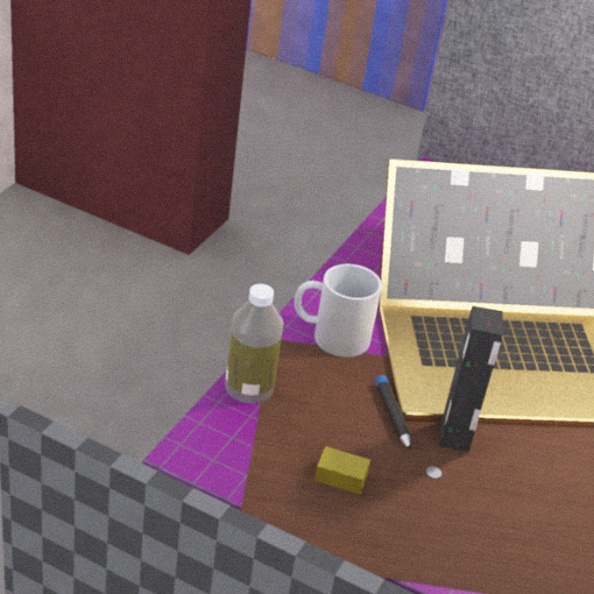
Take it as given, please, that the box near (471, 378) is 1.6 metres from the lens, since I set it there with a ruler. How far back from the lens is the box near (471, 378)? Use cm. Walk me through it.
Distance ≈ 160.0 cm (given)
No estimate is needed, so the answer is 160.0 cm.
